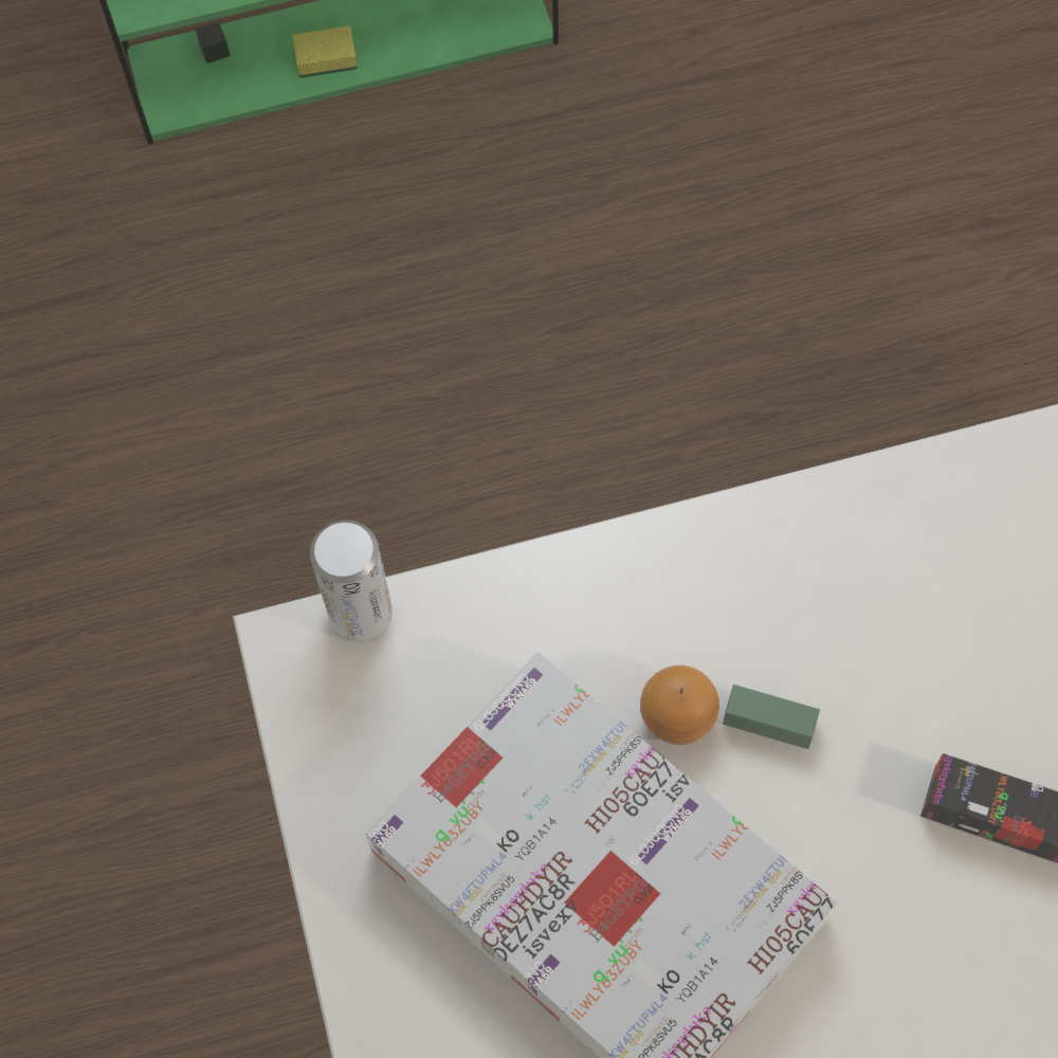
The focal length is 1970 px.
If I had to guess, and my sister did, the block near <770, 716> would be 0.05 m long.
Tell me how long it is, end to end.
0.07 m
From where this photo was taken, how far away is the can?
1.51 m
